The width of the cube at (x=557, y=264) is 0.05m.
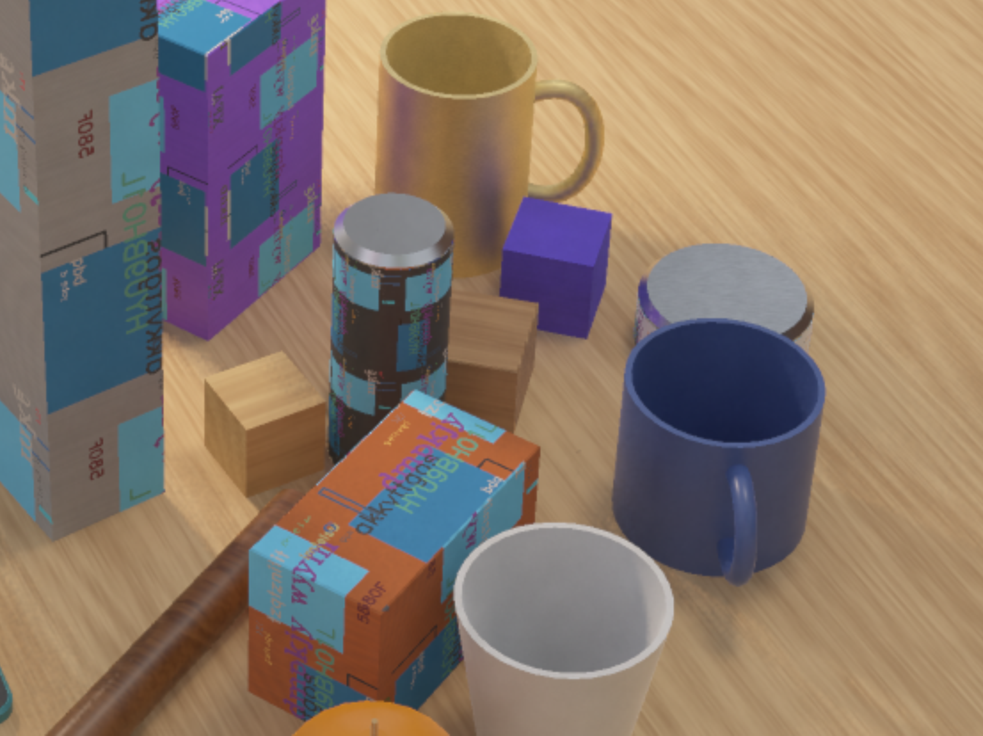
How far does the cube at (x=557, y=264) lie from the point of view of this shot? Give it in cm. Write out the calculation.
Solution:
Physical size ≈ 5.0 cm (your figure)
Edges: (501, 258), (604, 277)
Size in the image = √((604 − 501)² + (277 − 258)²) = 105 px
Focal length ≈ 2850 px
Distance = focal length × physical size / size in the image = 2850 × 5.0 / 105 = 135.7 cm
